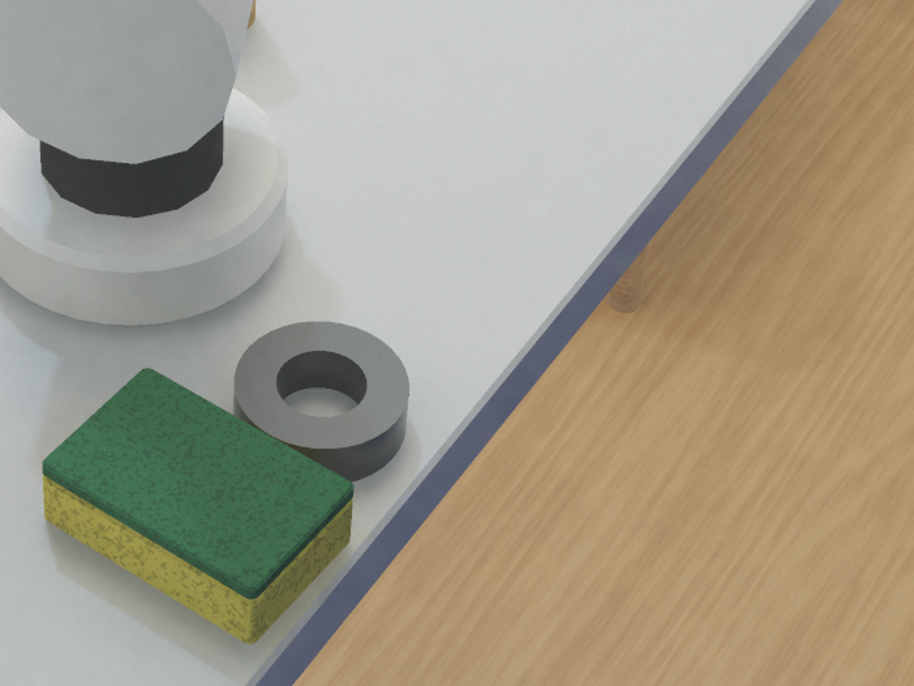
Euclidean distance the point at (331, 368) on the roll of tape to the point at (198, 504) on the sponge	10 cm
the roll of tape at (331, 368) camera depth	92 cm
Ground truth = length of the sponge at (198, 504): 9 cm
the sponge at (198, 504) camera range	81 cm
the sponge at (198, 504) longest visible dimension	9 cm
